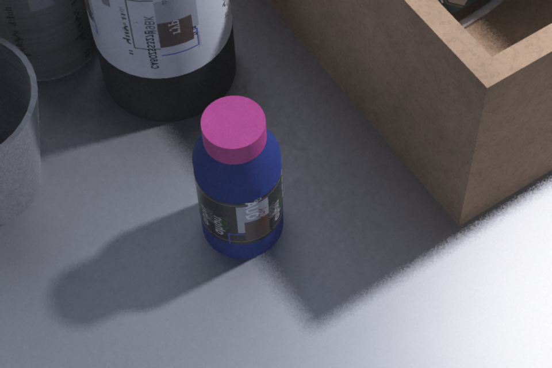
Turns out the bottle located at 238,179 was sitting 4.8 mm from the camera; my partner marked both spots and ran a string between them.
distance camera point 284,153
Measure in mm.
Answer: 653 mm
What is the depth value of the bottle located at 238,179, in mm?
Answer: About 561 mm, going by the photo. Is 4.8 mm a typo?
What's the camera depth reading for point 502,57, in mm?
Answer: 534 mm
